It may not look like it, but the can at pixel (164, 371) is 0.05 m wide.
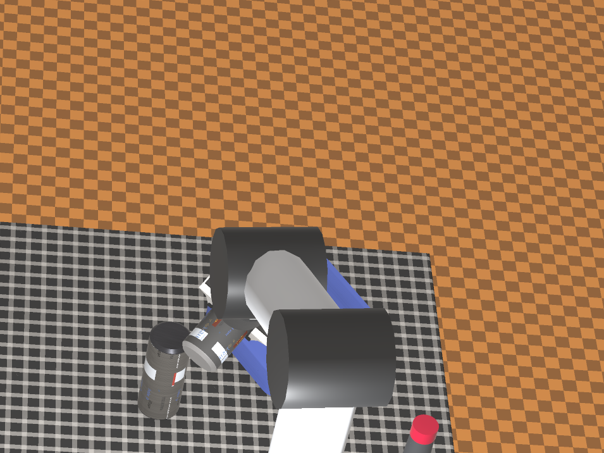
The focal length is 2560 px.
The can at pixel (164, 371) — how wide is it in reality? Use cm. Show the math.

True size ≈ 5.0 cm (given)
Answer: 5.0 cm
